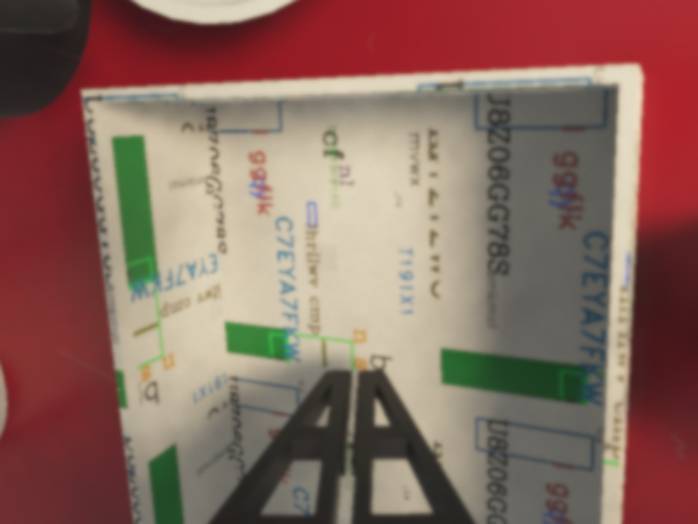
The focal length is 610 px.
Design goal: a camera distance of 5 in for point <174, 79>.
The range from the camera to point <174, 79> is 6 in.
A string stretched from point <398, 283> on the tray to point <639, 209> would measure 2 in.
